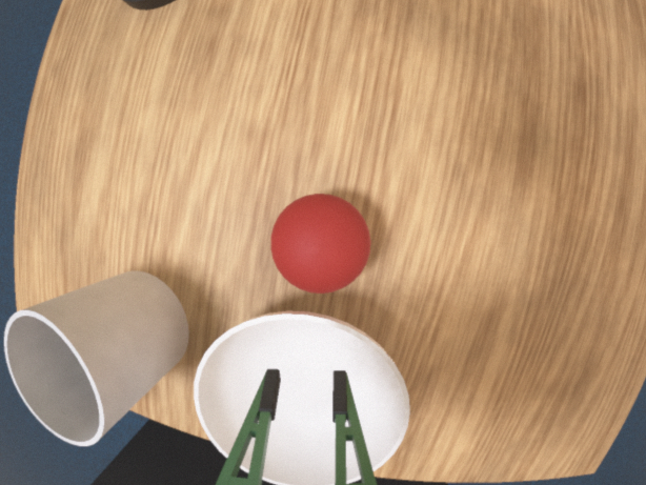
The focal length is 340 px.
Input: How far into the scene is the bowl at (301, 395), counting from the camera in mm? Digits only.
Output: 235
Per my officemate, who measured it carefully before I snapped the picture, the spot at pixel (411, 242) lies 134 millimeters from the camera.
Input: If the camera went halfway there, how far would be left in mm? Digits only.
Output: 67
